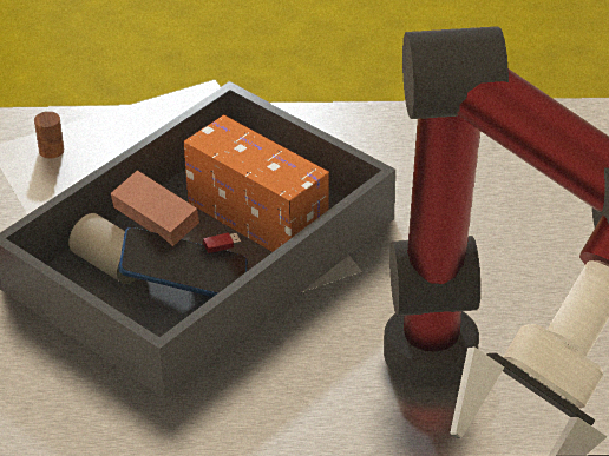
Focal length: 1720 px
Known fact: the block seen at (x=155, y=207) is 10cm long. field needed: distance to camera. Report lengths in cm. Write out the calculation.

Actual span ≈ 10.0 cm (given)
Endpoints: (120, 185), (190, 230)
Apparent span = √((190 - 120)² + (230 - 185)²) = 83 px
Distance from the camera = focal length · actual span / apparent span = 1720 · 10.0 / 83 = 207.2 cm
